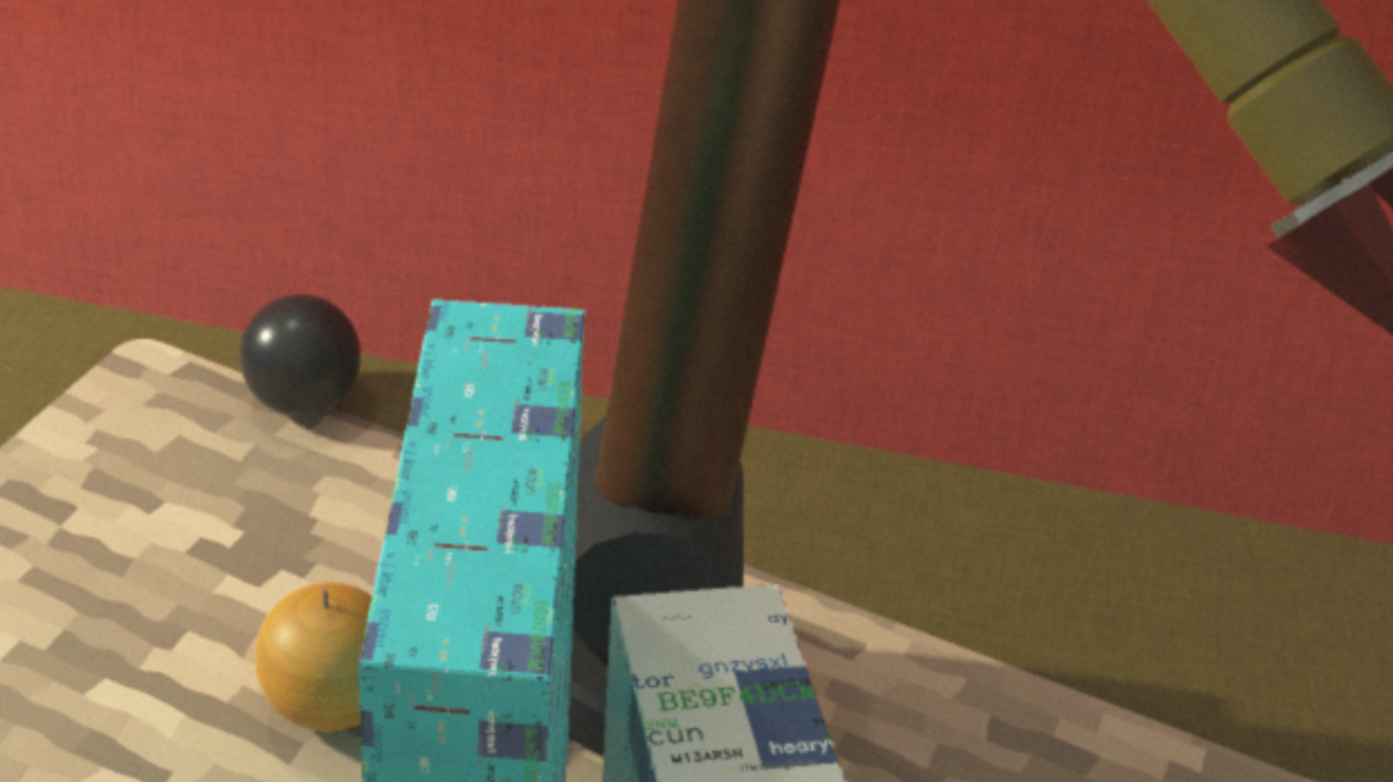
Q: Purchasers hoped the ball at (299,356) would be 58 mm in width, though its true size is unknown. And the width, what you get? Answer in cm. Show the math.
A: Depth ≈ 111.4 cm
Opposite edges: (239, 355), (360, 355)
Apparent size = 360 - 239 = 121 px
Focal length ≈ 2070 px
Actual size = depth · apparent size / focal length = 111.4 · 121 / 2070 = 6.5 cm
